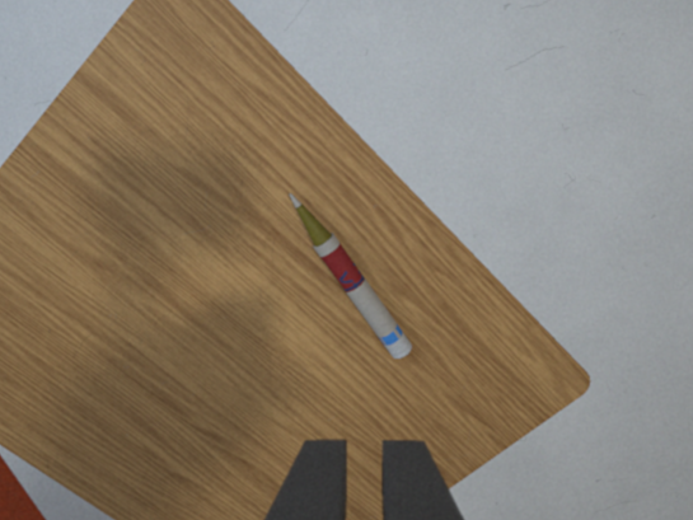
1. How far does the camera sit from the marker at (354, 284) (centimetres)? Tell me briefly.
Maybe 34.8 cm.
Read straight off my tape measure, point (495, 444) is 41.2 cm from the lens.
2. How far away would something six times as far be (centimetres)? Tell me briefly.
It works out to 247.2 cm.
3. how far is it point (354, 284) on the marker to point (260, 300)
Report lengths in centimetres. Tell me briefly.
I get 6.7 cm.
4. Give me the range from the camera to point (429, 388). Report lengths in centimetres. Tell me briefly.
39.4 cm.
